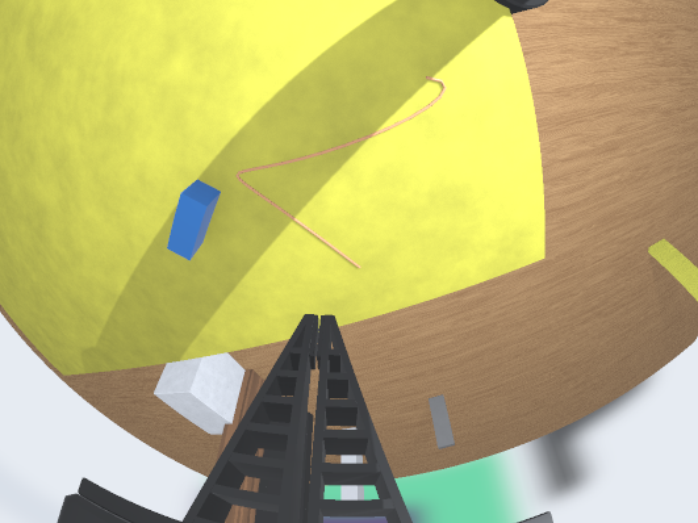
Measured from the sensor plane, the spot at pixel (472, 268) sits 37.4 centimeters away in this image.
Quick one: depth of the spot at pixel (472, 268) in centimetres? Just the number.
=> 37.4
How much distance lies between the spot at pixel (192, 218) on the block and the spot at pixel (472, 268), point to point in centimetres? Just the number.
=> 34.7
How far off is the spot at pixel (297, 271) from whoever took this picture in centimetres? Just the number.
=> 37.3
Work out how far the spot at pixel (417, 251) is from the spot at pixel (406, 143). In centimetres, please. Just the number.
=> 13.4
